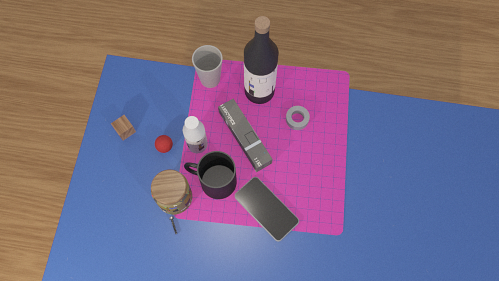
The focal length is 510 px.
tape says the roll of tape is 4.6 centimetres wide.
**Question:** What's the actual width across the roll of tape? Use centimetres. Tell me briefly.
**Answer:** The width of the roll of tape is 4.6 centimetres.

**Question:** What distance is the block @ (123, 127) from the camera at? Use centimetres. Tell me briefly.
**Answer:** The camera is separated from the block @ (123, 127) by 98.7 centimetres.

